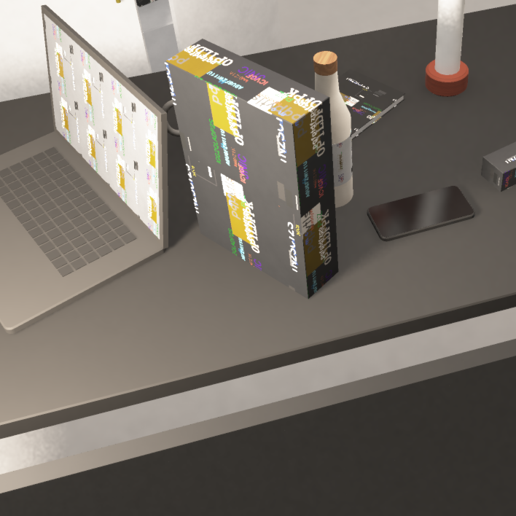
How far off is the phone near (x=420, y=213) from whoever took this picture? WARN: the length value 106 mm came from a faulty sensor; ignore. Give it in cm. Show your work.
Physical span ≈ 14.2 cm
Edge pixels: (373, 225), (467, 200)
Span in pixels = √((467 − 373)² + (225 − 200)²) = 97 px
Focal length ≈ 860 px
Depth = focal length × physical span ÷ span in pixels = 860 × 14.2 ÷ 97 = 125.9 cm
